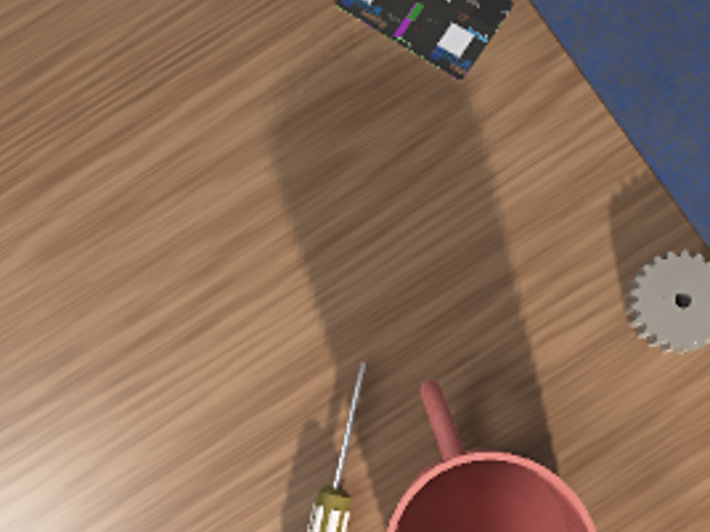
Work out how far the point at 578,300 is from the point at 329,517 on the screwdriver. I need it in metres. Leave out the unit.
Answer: 0.169
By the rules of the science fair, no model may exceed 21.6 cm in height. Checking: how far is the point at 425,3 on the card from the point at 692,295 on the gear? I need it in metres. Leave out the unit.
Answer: 0.214
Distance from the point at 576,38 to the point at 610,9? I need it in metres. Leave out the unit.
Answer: 0.074
